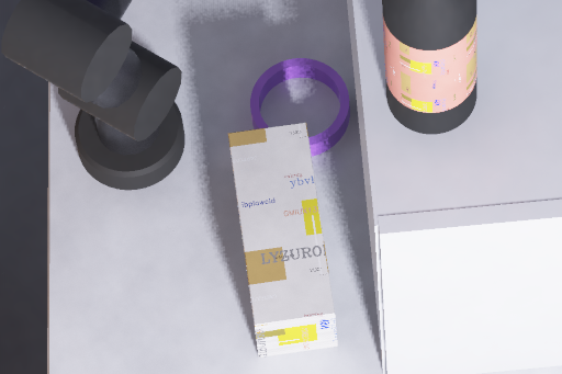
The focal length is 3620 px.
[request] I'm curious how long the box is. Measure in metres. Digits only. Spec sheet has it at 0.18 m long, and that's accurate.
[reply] 0.18
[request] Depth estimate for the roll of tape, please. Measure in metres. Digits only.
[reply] 2.97
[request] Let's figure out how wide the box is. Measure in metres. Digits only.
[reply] 0.06
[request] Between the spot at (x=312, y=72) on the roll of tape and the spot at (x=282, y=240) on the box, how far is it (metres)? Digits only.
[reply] 0.18
